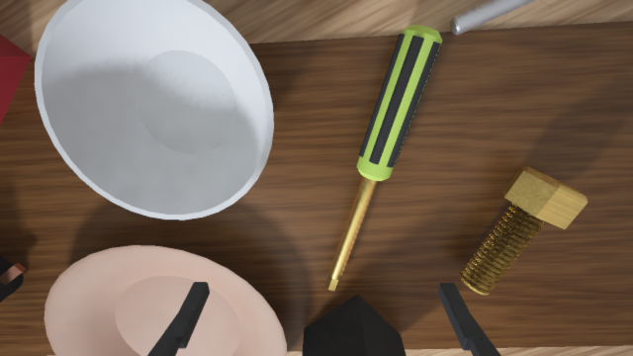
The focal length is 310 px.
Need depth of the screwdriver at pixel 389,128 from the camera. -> about 153 millimeters
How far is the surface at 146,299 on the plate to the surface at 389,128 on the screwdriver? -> about 201 millimeters
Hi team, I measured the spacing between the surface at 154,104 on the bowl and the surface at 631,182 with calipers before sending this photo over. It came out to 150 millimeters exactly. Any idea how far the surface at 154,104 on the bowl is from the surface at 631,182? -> 150 millimeters
